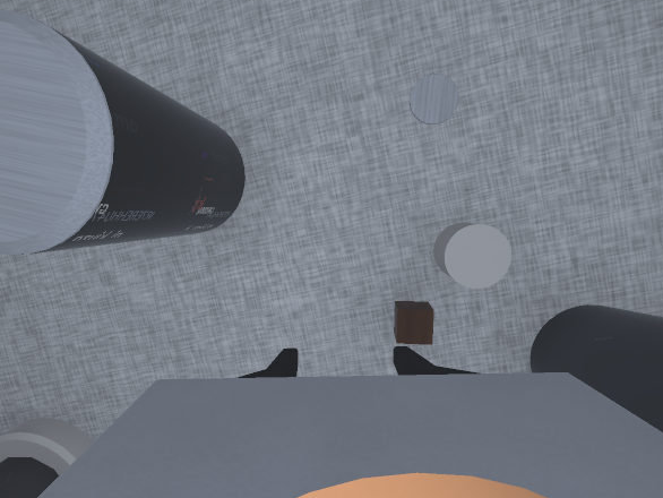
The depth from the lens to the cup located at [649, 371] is 5 in.
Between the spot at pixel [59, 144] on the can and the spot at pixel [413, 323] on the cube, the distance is 7 in.
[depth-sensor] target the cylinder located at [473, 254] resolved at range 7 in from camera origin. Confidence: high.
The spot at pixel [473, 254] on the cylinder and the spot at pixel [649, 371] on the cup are 3 in apart.
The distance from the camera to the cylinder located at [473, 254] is 7 in.
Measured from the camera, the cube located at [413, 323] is 8 in away.
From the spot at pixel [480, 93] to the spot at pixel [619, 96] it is 3 in.
